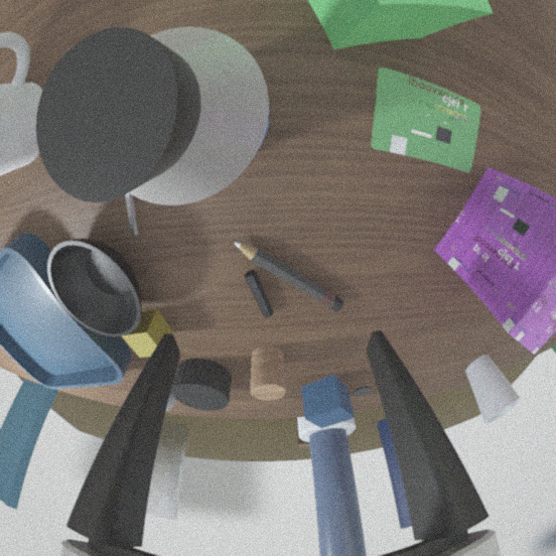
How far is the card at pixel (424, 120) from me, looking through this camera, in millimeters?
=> 115 mm.
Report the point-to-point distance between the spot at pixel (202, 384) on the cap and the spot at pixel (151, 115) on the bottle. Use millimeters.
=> 228 mm.
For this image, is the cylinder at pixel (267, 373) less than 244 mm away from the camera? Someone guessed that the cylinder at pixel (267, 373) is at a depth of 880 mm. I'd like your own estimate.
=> Yes.
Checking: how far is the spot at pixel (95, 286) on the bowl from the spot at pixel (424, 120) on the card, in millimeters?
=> 280 mm.
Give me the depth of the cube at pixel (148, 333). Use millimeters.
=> 174 mm.
